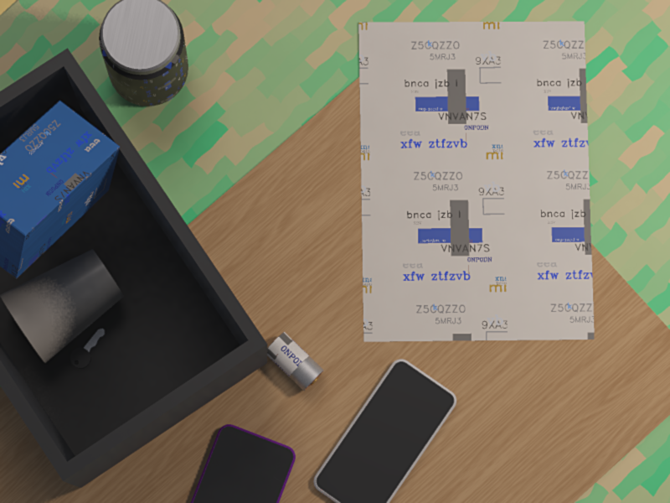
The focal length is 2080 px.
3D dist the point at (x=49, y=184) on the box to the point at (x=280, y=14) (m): 0.34
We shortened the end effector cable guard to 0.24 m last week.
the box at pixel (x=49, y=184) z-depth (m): 1.69
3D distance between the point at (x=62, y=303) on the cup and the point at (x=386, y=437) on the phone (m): 0.31
